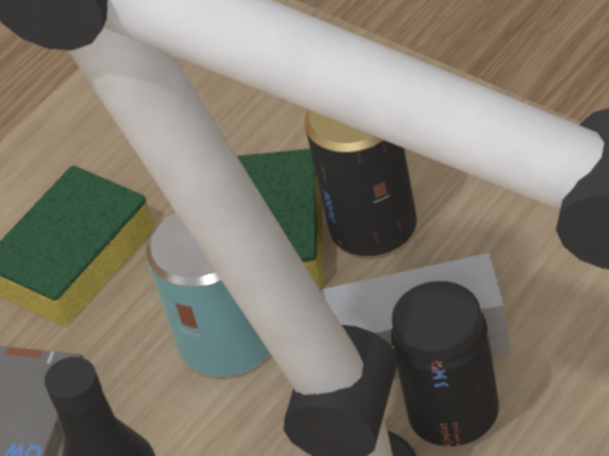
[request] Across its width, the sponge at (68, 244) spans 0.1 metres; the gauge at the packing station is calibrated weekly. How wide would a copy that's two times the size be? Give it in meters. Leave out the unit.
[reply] 0.2
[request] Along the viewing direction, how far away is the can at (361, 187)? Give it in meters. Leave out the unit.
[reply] 1.95
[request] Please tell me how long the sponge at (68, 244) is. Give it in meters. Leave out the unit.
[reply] 0.15
